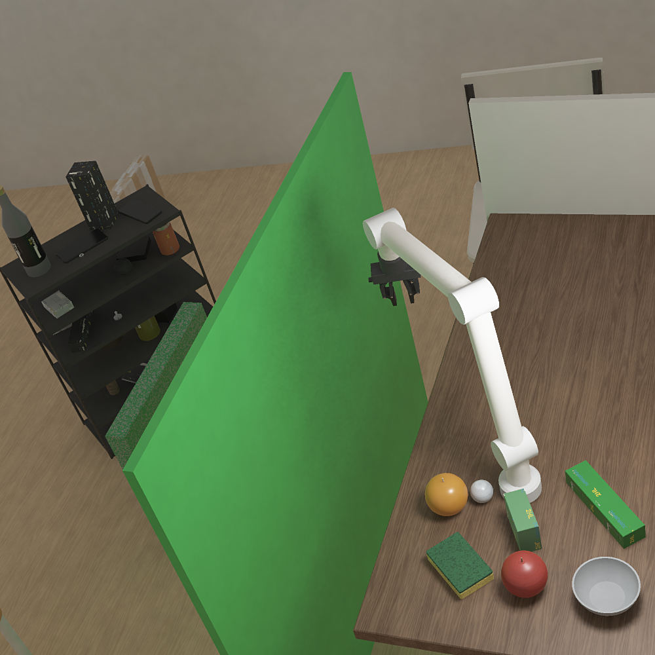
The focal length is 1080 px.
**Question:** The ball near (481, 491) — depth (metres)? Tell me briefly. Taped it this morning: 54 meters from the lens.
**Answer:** About 1.99 meters, going by the photo. Is 54 meters a typo?

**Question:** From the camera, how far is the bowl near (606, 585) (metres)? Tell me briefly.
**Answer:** The bowl near (606, 585) sits about 1.83 meters away.

